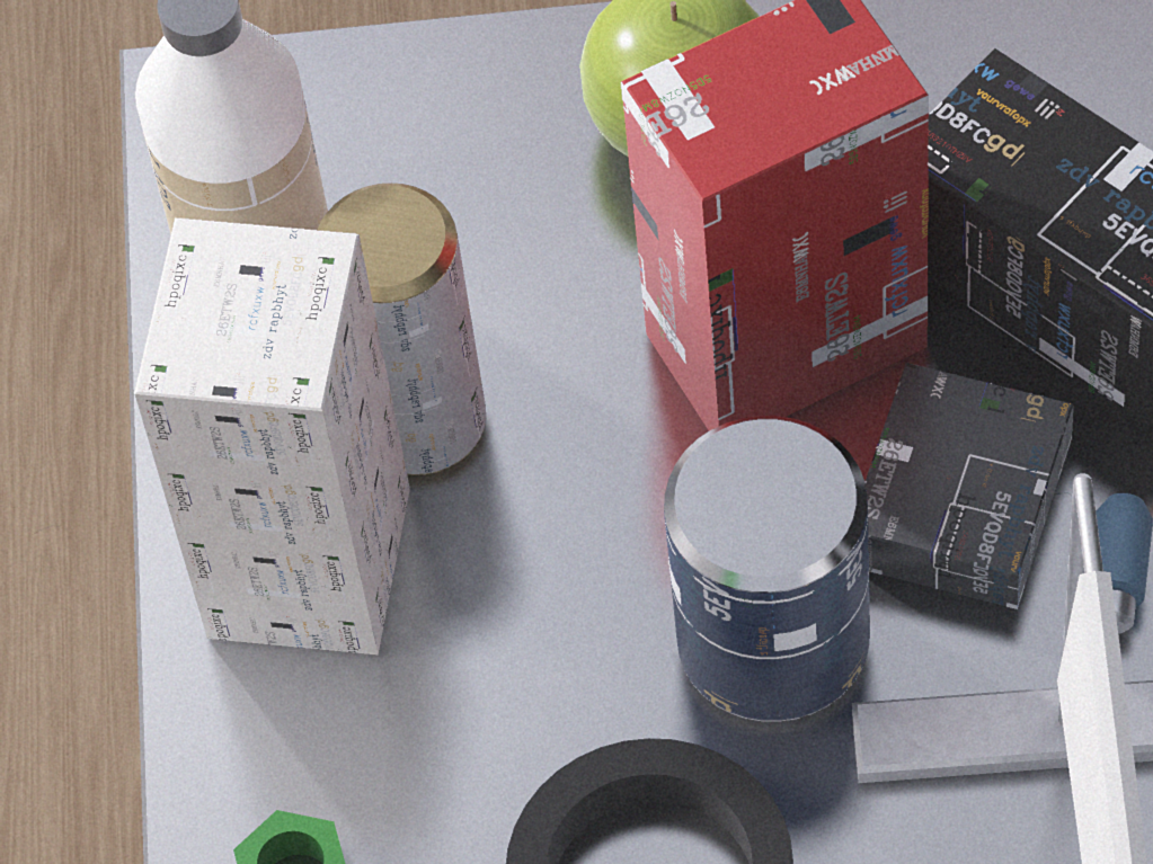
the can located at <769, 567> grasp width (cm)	7
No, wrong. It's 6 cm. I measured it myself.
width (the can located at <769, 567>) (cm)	6
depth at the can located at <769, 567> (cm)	128
